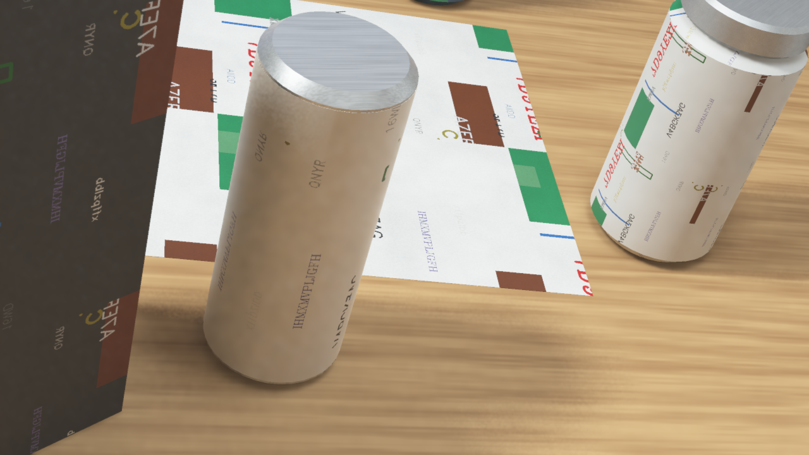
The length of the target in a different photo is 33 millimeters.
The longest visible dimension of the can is 138 millimeters.
